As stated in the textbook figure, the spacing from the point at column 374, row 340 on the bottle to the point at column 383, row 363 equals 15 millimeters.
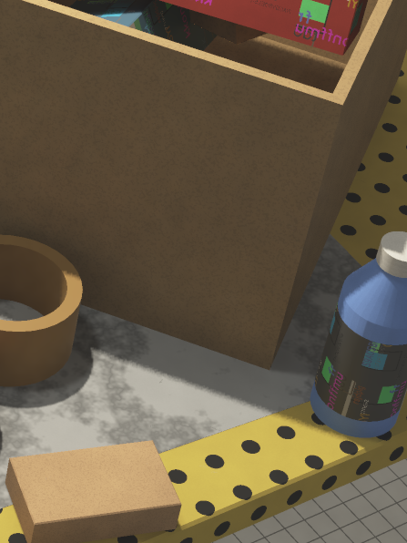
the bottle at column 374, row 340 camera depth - 923 millimeters.
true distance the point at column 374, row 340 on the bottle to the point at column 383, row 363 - 15 millimeters.
